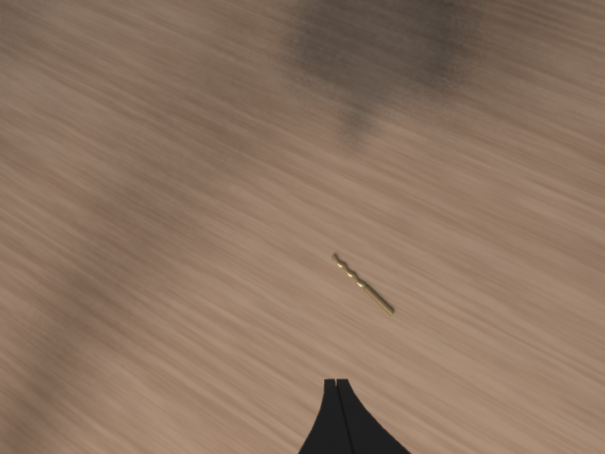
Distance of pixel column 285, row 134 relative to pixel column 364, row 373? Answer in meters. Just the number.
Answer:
0.19
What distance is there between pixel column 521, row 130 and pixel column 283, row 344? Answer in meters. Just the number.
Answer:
0.23
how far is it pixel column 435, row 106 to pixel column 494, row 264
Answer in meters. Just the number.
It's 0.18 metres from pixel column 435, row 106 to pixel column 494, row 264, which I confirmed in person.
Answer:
0.18
